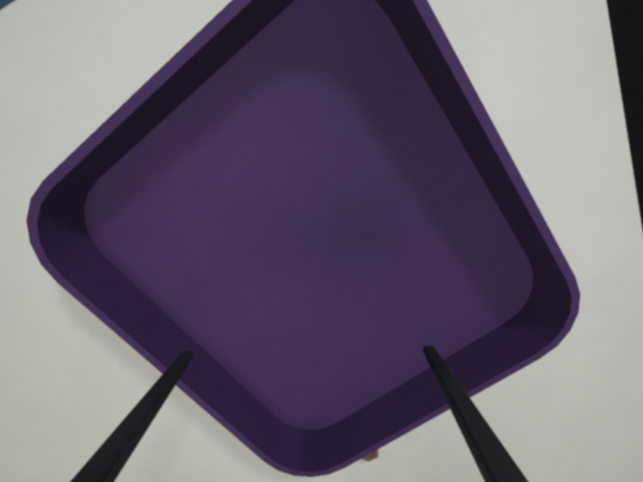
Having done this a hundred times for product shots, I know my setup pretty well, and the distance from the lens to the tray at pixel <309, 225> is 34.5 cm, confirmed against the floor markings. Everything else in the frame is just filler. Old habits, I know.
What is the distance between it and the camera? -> The answer is 34.5 cm.
